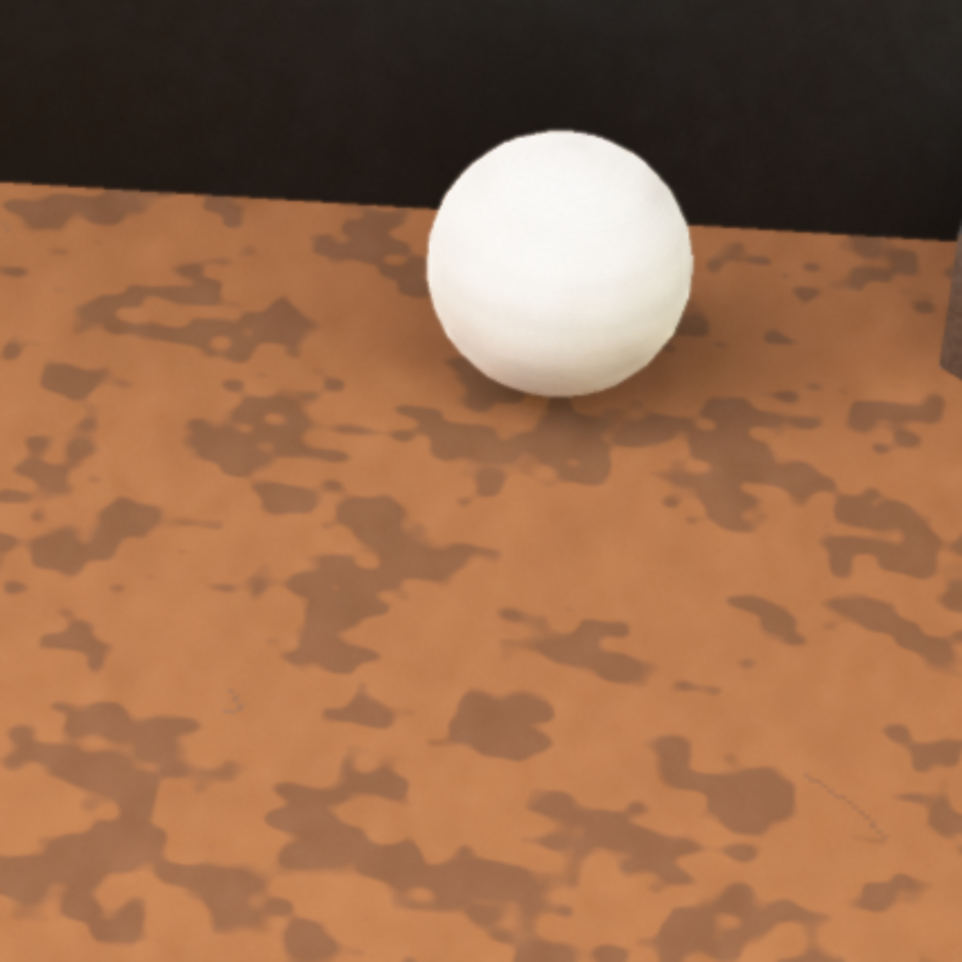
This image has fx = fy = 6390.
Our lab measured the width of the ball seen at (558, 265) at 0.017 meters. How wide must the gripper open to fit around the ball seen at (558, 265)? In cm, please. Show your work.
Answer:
Real size ≈ 1.7 cm (your figure)
Answer: 1.7 cm
